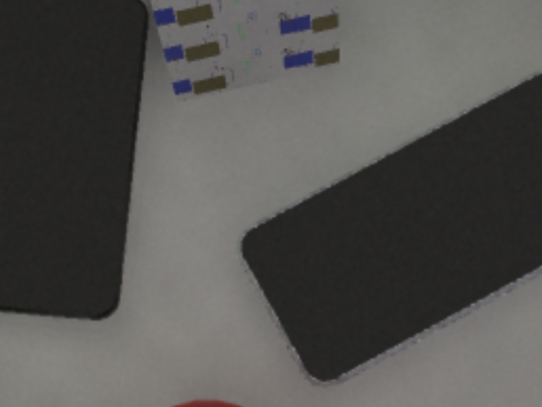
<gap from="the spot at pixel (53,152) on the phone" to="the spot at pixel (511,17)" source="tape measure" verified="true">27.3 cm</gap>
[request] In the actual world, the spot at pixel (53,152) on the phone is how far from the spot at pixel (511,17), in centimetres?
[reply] 27.3 cm
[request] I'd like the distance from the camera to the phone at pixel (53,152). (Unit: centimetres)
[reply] about 161.9 cm
